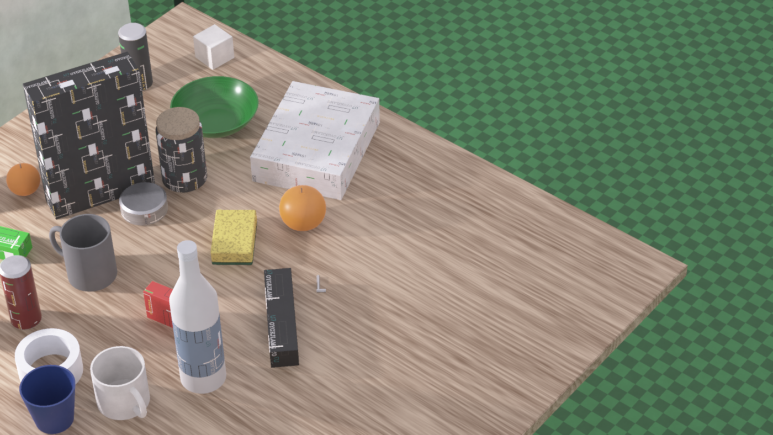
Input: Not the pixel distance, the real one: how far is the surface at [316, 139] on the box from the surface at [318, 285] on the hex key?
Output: about 1.1ft
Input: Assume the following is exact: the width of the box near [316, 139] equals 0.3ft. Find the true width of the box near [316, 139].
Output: 0.3ft
